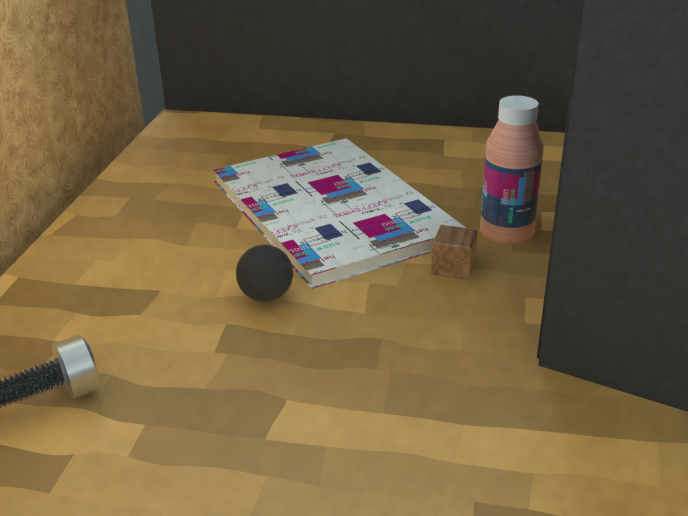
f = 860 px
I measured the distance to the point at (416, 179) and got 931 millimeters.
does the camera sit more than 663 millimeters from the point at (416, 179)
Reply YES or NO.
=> YES.
